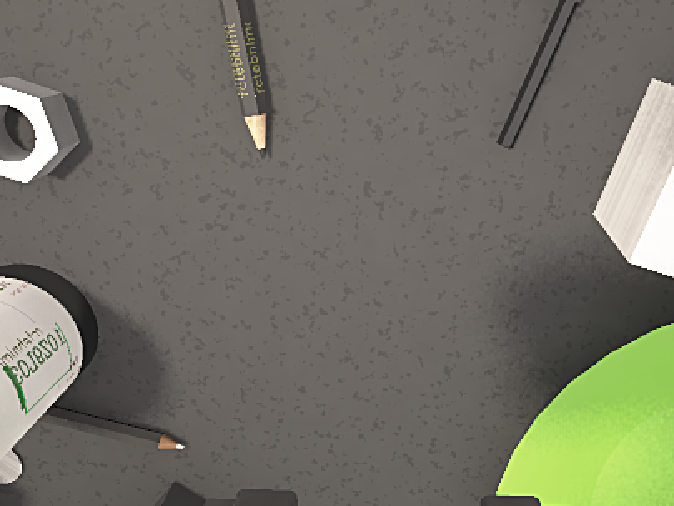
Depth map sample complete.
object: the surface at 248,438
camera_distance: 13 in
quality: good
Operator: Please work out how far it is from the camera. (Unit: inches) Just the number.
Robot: 13
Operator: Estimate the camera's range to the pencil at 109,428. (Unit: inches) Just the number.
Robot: 12.9
